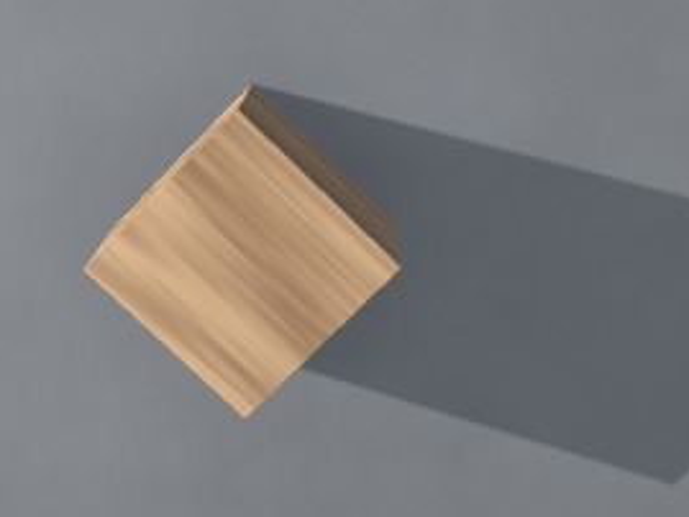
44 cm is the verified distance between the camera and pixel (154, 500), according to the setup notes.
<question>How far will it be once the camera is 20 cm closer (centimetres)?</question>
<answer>24 cm</answer>
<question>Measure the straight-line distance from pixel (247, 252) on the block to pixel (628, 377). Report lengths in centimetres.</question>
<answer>Around 13.4 cm</answer>
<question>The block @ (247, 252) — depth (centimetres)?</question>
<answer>Around 36.4 cm</answer>
